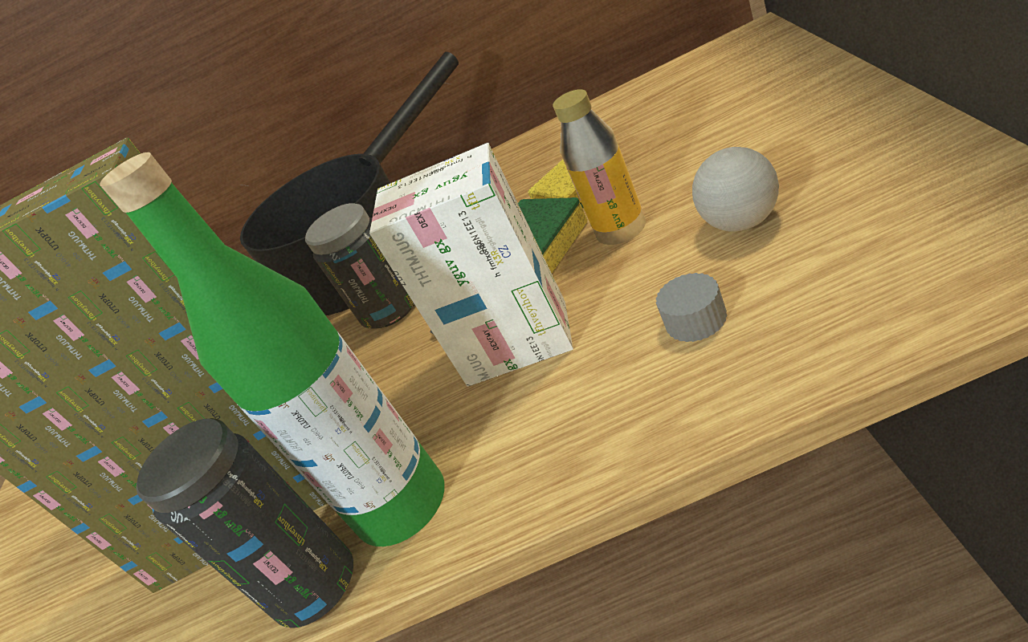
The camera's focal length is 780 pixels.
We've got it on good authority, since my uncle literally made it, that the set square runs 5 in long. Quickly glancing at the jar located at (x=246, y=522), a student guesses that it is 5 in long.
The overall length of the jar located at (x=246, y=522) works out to 6 in.
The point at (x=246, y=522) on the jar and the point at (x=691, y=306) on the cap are 13 in apart.
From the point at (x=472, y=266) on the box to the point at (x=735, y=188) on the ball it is 9 in.
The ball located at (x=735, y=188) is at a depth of 24 in.
